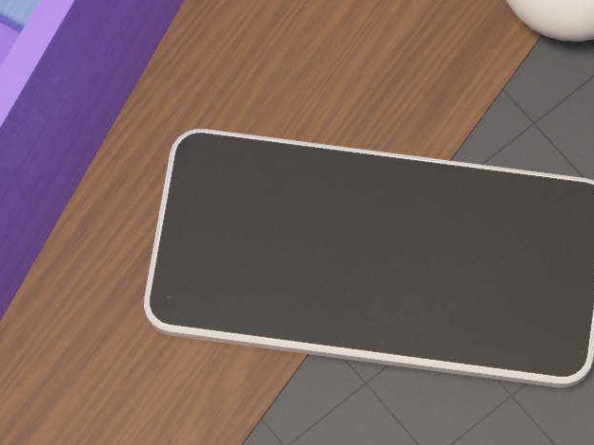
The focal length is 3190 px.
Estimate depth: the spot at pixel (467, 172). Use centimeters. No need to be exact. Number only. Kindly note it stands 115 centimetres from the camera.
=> 115
